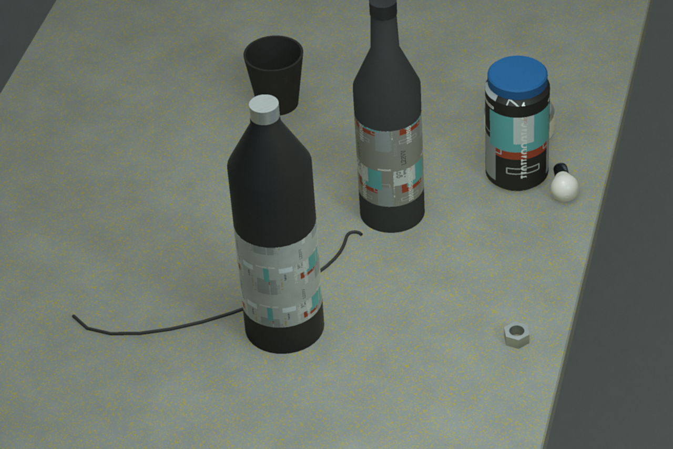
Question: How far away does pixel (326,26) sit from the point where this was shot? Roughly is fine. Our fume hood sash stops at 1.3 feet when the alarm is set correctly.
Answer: 9 feet

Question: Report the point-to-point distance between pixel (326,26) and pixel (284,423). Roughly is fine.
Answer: 2 feet

